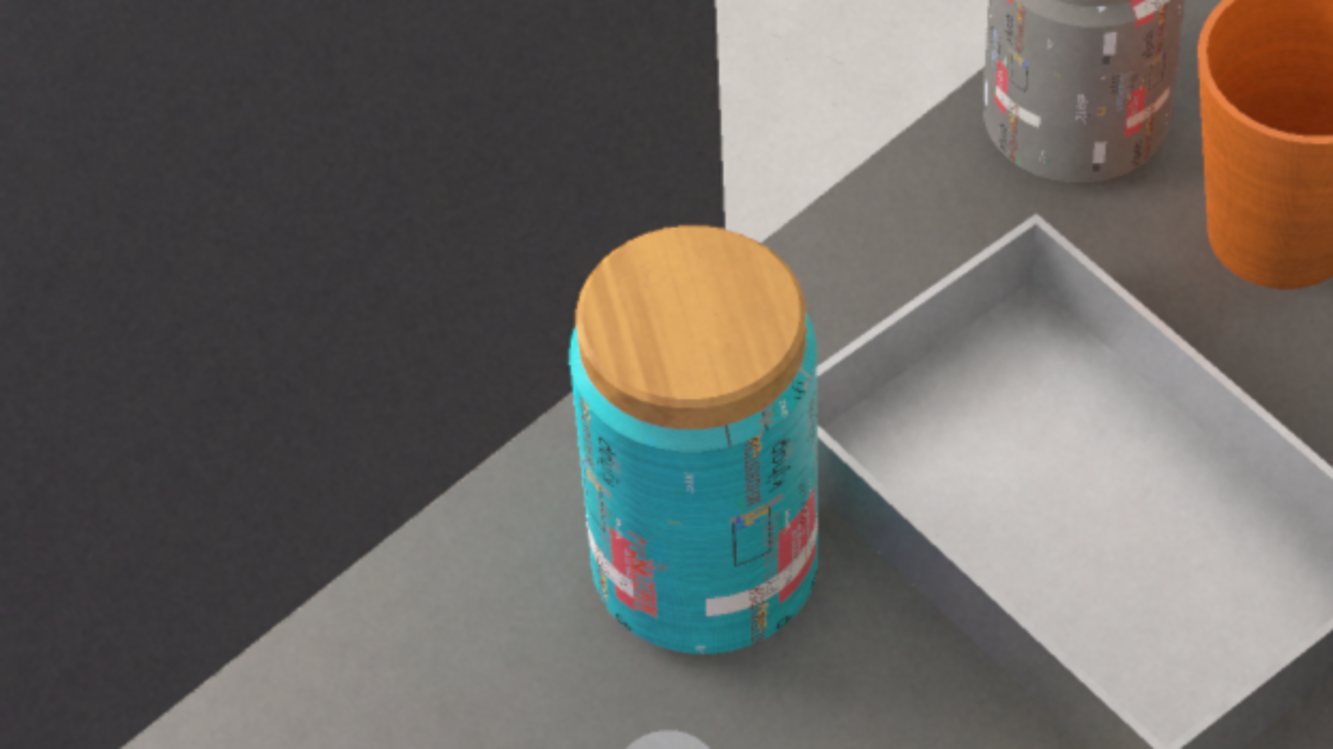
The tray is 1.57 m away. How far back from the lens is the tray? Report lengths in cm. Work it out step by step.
Distance from the camera ≈ 157.0 cm (as stated)
So the depth is 157.0 cm.
